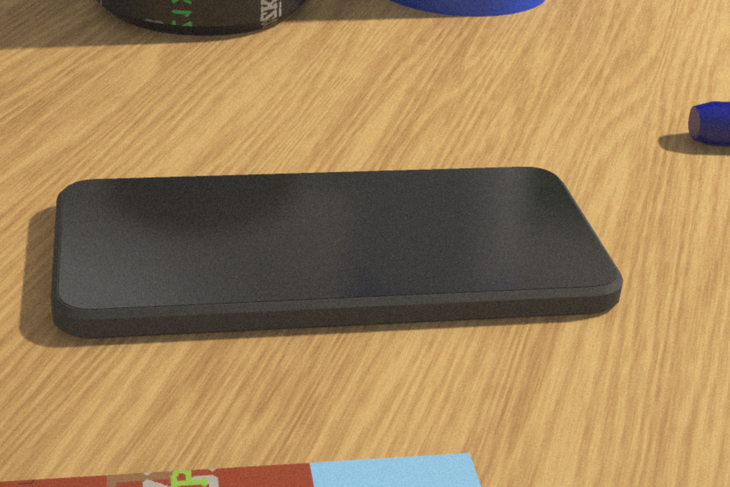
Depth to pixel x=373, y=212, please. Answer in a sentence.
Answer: The depth is 36.3 centimeters.
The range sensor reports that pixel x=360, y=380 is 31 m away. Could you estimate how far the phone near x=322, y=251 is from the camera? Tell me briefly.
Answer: Around 34.4 centimeters.
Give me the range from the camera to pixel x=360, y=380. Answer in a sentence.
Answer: I think there's been a mix-up: it looks like 31 centimeters, not 31 m.
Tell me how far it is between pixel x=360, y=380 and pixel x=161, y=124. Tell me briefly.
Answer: About 14.7 centimeters.
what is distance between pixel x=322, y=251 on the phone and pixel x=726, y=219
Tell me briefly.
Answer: About 12.5 centimeters apart.
